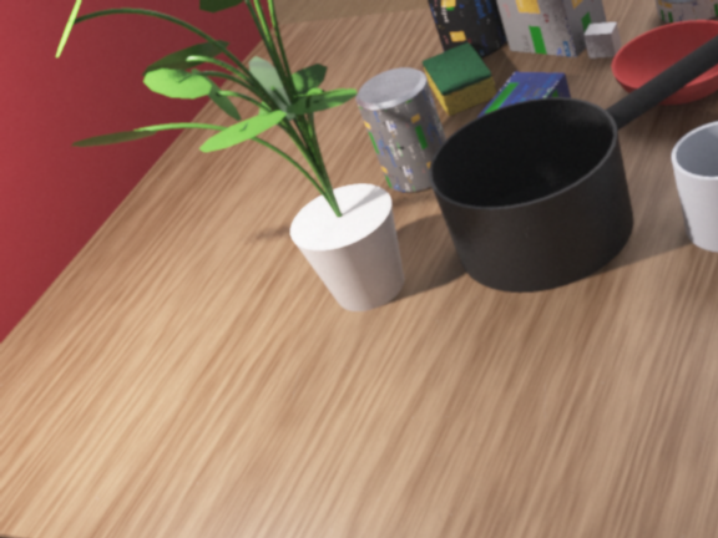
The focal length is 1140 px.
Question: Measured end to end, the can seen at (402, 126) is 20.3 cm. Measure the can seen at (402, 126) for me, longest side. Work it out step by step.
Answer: Real size ~ 20.3 cm (from the question)
So the length is 20.3 cm.
